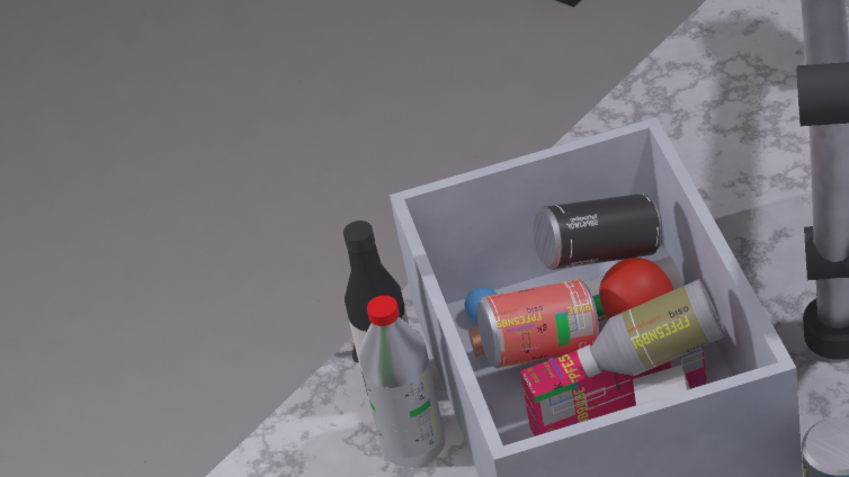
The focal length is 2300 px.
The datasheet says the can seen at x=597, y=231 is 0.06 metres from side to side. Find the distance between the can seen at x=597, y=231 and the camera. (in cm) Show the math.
Actual size: about 6.0 cm (your figure)
Edges: (593, 200), (602, 262)
Size in the image = sqrt((602 - 593)^2 + (262 - 200)^2) = 63 px
Depth = focal length * actual size / size in the image = 2300 * 6.0 / 63 = 219.0 cm
